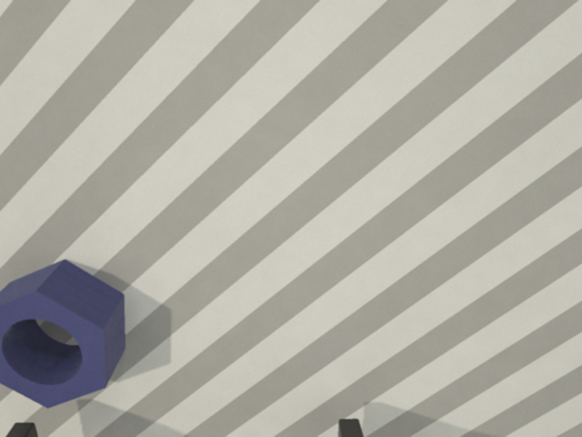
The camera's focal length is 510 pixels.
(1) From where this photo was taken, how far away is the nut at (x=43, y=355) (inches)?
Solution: approximately 5.6 inches
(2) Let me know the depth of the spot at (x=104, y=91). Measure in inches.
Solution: approximately 4.7 inches
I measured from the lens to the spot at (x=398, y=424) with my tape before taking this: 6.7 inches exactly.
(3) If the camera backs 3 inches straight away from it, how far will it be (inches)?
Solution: 9.7 inches
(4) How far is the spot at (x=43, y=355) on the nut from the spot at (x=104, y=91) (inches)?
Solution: approximately 3.2 inches
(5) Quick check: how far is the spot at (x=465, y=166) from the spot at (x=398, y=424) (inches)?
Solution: approximately 3.5 inches
